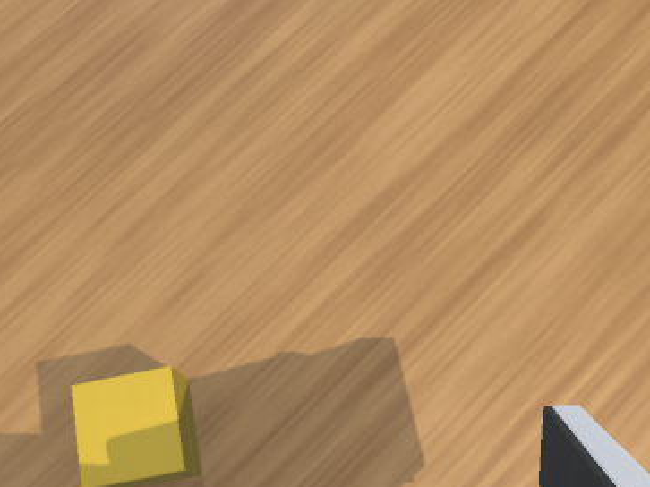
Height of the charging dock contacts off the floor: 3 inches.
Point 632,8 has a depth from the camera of 10 inches.
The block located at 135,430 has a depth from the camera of 8 inches.
